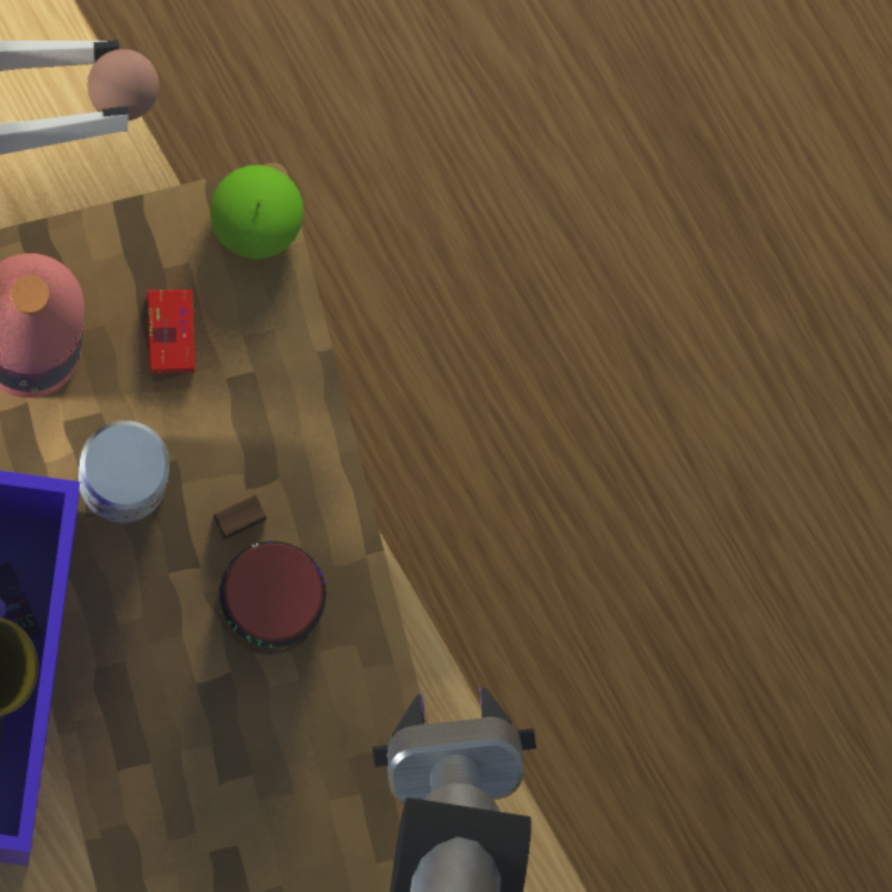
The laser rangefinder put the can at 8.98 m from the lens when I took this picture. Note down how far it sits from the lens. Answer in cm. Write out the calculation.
Depth ~ 898.0 cm (given)
Answer: 898.0 cm
